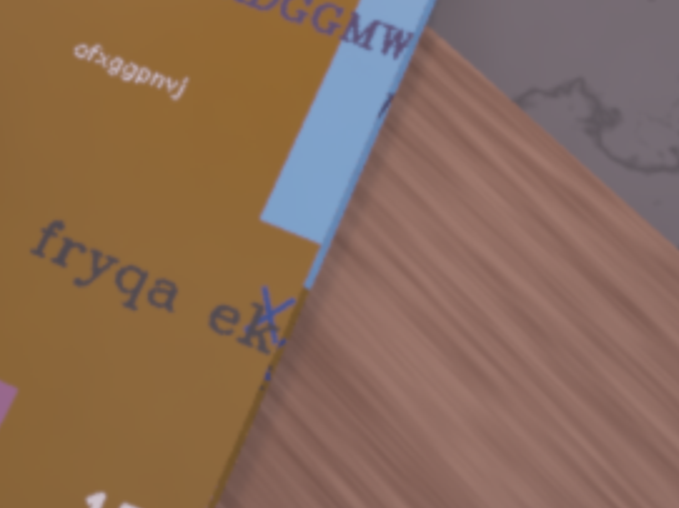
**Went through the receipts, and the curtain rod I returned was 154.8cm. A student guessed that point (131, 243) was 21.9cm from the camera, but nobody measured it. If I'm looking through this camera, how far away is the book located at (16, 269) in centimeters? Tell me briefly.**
Estimated at 22.1cm.

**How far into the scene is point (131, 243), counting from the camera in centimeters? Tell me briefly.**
I'd say 22.5cm.

